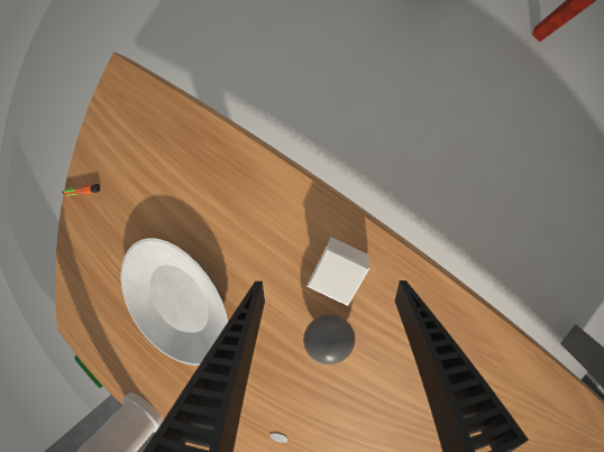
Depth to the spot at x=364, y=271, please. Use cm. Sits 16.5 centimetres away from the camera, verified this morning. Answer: 16.5 cm
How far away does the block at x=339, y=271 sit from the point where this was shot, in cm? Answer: 16.8 cm
